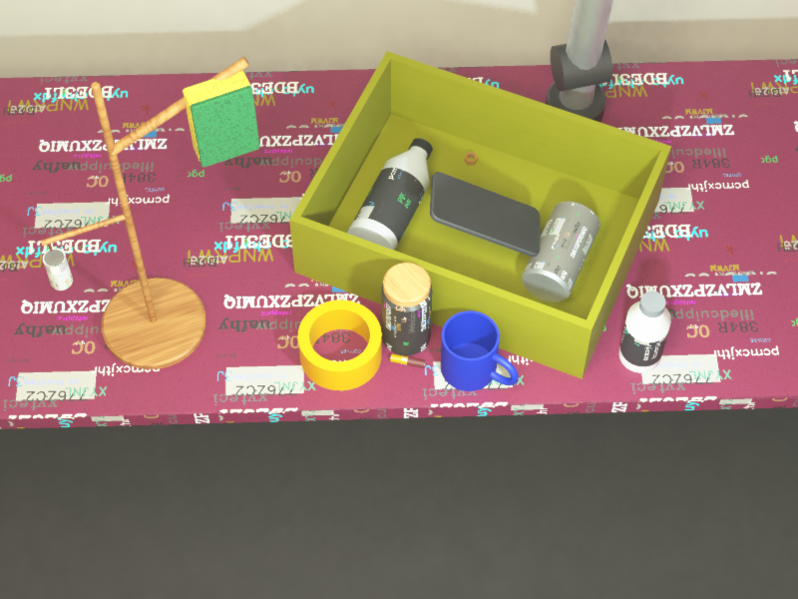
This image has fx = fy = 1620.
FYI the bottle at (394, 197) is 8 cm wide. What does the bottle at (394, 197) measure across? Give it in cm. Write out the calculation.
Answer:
Real span ~ 8.0 cm (given)
No estimate is needed, so the answer is 8.0 cm.
